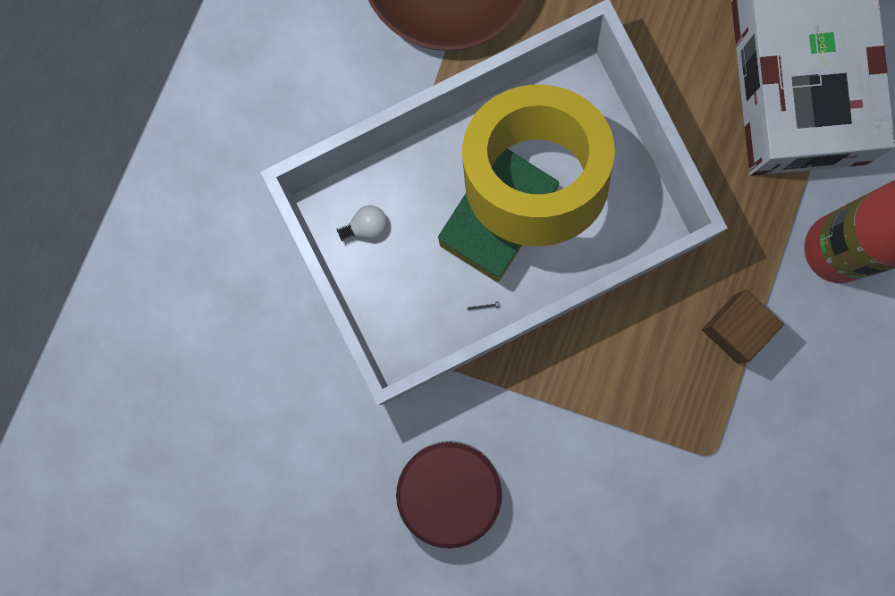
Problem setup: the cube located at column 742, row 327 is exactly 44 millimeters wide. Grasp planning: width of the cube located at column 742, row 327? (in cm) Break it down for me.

True size = 4.4 cm (given)
No estimate is needed, so the answer is 4.4 cm.
